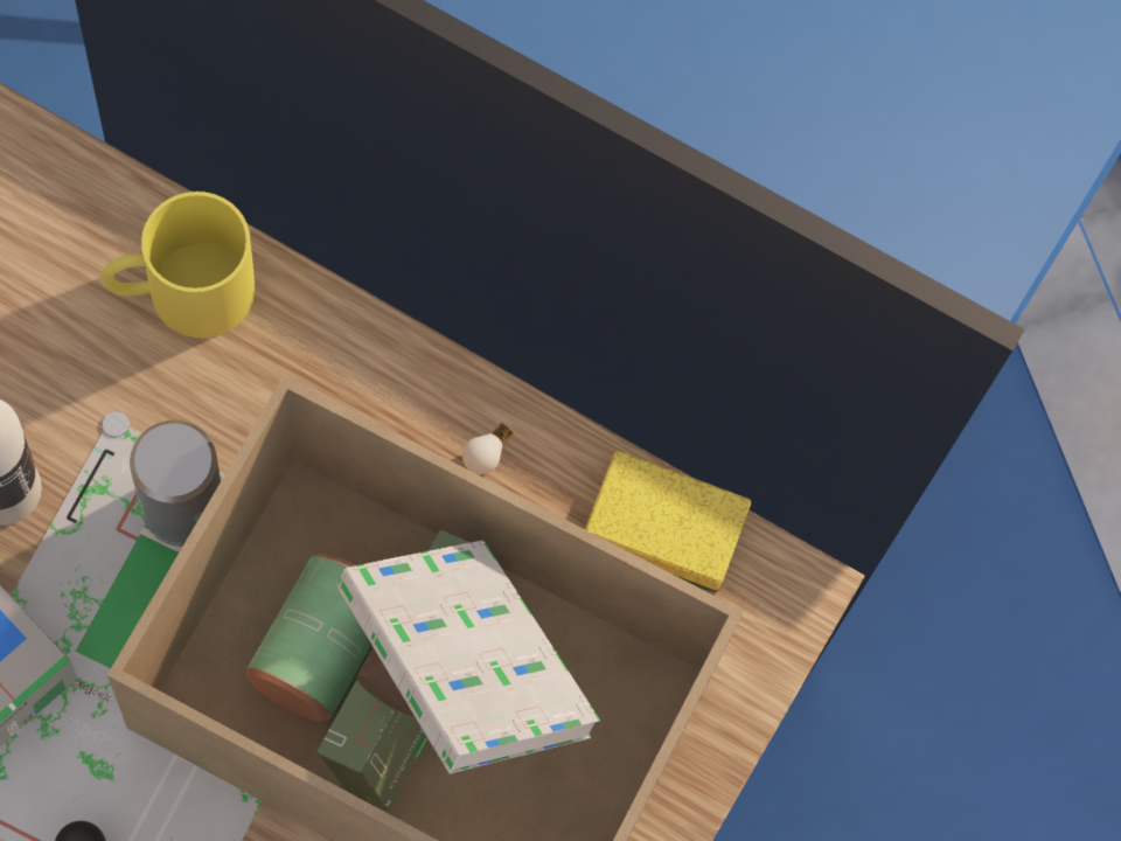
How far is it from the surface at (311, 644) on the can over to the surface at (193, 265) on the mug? 36 centimeters
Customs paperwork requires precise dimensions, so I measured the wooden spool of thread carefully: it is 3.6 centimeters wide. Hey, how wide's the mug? 11 centimeters
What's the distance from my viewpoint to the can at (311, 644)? 207 centimeters
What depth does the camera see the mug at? 225 centimeters
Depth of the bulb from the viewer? 217 centimeters
